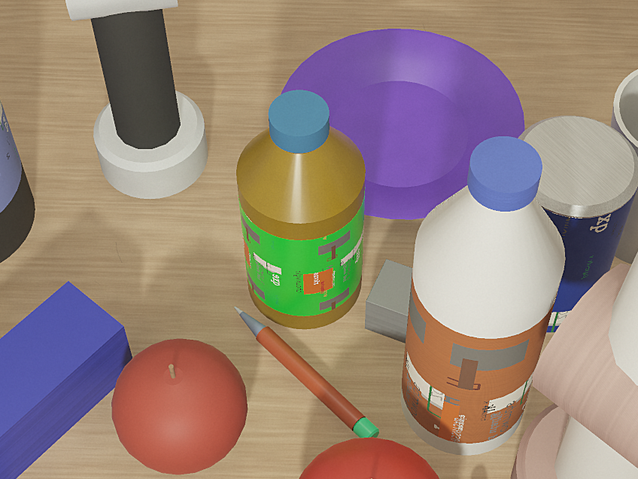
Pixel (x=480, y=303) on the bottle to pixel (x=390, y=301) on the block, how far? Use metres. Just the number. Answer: 0.146
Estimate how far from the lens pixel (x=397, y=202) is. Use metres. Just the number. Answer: 0.737
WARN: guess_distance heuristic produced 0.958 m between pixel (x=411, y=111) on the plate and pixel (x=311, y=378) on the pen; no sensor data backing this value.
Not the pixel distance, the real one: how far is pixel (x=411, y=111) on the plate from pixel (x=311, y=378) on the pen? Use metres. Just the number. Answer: 0.209
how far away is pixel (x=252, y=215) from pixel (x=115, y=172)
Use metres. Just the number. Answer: 0.145
